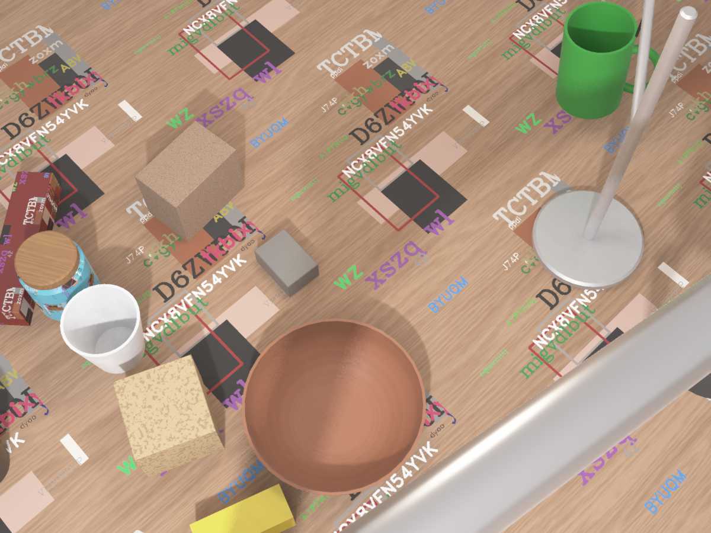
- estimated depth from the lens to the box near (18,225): 1072 millimetres.
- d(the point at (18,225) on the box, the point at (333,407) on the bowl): 422 millimetres.
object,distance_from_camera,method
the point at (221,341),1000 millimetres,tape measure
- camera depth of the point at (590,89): 984 millimetres.
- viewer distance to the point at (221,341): 1000 millimetres.
